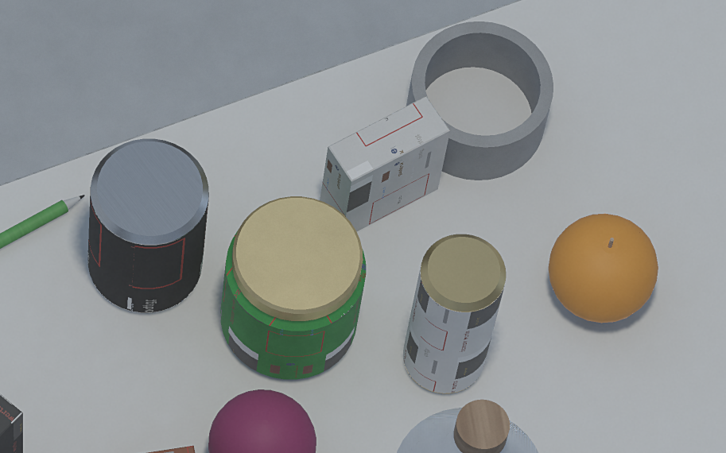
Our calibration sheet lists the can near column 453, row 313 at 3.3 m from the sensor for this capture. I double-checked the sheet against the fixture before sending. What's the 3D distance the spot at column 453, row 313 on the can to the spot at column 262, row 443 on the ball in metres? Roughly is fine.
0.2 m
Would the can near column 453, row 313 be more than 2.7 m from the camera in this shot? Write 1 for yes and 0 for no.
1
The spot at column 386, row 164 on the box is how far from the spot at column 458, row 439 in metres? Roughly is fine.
0.5 m
